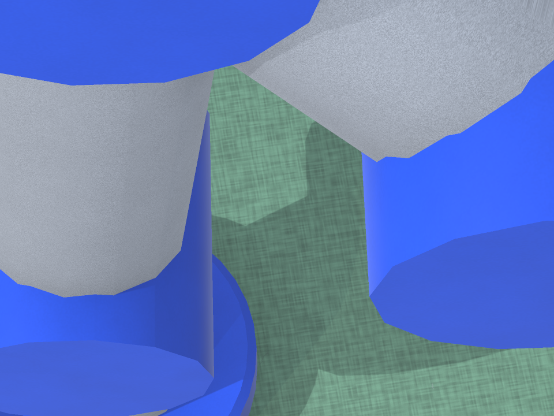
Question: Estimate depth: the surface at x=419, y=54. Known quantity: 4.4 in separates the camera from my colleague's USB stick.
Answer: Approximately 15.8 in.

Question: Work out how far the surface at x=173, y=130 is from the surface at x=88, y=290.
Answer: Approximately 4.6 in.

